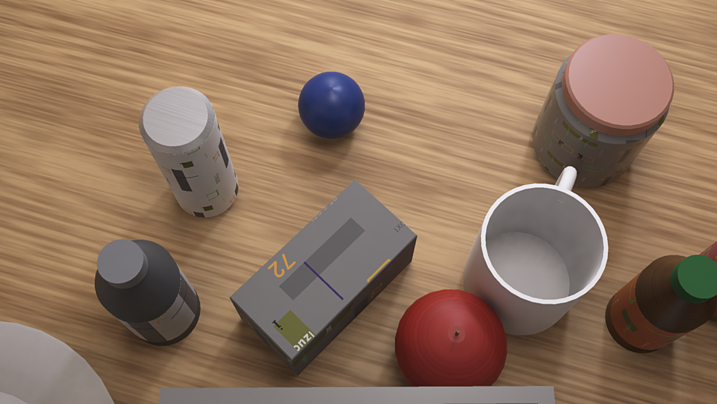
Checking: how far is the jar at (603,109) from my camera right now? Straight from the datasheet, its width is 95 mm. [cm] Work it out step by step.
Real span ≈ 9.5 cm (given)
Edges: (556, 75), (645, 144)
Span in the image = √((645 - 556)² + (144 - 75)²) = 113 px
Focal length ≈ 810 px
Depth = focal length × real span / span in the image = 810 × 9.5 / 113 = 68.1 cm
